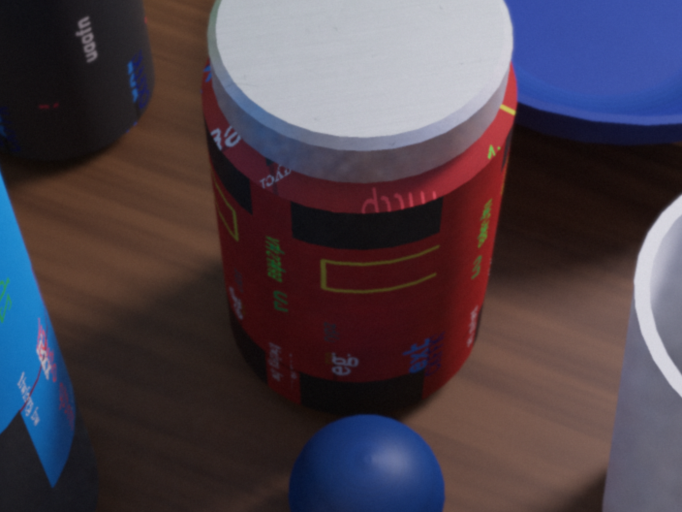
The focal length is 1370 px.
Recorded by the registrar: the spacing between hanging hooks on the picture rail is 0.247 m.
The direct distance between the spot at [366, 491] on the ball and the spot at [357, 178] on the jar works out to 0.081 m.
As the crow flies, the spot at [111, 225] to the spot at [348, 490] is 0.132 m.
